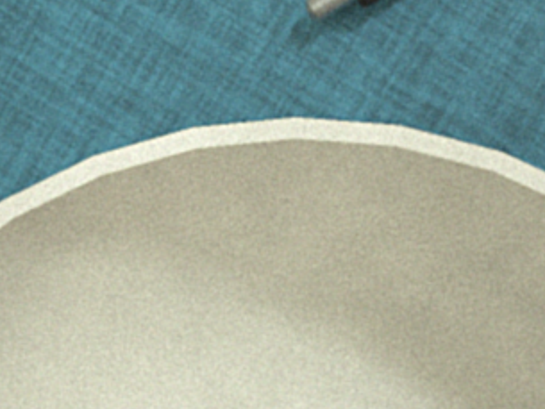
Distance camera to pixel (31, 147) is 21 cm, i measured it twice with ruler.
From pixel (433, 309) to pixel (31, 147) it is 12.1 cm.
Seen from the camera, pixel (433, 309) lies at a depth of 17.6 cm.
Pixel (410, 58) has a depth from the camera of 20 cm.
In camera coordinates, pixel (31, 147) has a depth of 21 cm.
